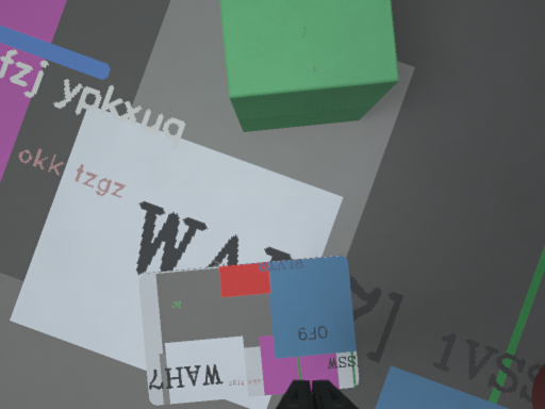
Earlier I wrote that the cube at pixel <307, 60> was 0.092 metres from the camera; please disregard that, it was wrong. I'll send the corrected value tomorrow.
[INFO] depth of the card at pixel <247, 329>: 0.147 metres.
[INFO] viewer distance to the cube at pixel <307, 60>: 0.101 metres.
